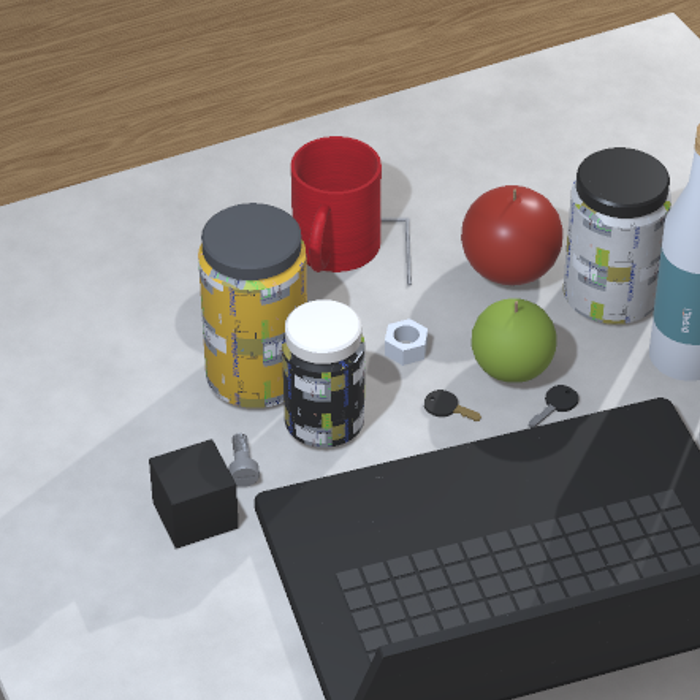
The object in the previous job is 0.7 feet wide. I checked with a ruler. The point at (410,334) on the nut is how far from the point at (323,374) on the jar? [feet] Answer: 0.5 feet.
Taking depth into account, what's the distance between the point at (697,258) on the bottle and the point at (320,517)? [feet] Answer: 1.1 feet.
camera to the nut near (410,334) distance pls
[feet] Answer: 5.8 feet.
